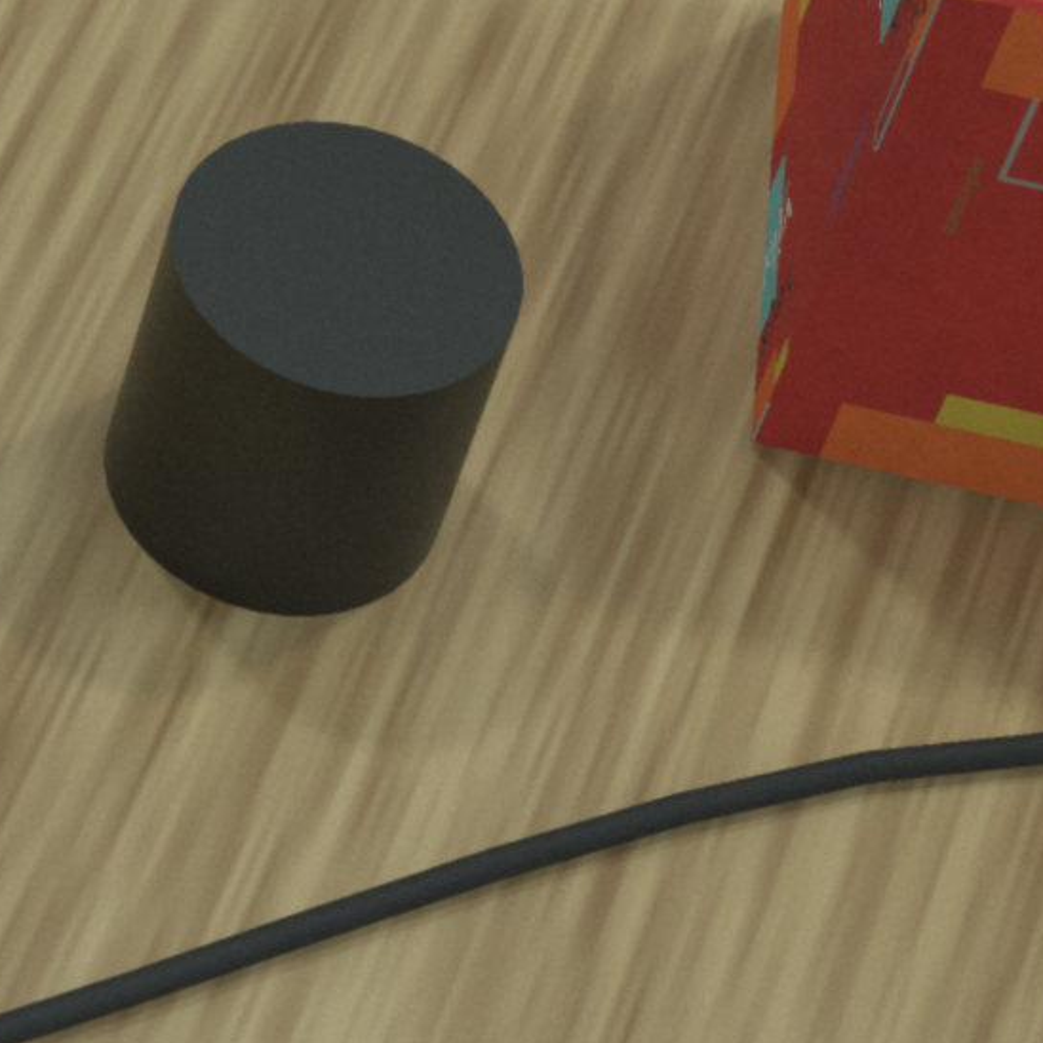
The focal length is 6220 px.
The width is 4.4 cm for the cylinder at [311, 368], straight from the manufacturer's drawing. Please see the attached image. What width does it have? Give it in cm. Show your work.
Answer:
Real size = 4.4 cm (given)
No estimate is needed, so the answer is 4.4 cm.
